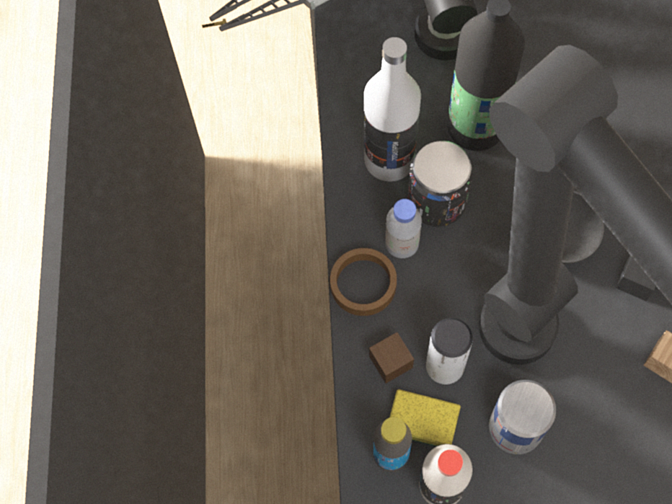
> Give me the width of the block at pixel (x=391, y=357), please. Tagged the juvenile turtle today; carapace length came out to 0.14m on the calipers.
0.05m.
